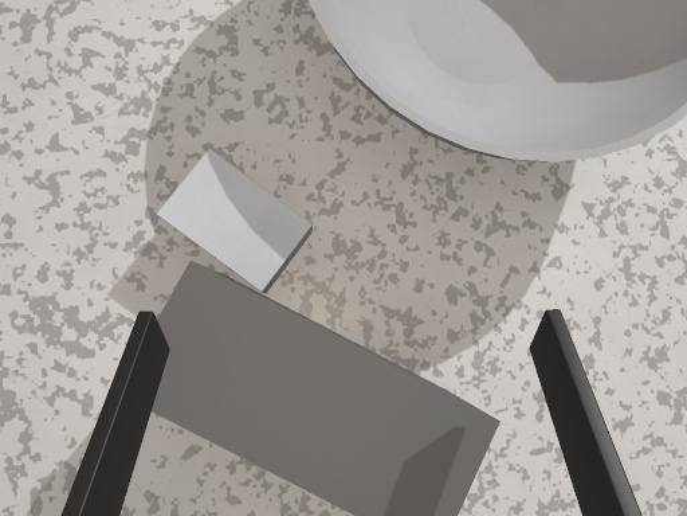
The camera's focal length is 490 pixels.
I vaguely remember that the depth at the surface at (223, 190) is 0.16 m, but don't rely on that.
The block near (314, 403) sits 0.138 m from the camera.
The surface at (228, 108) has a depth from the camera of 0.2 m.
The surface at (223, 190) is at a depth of 0.176 m.
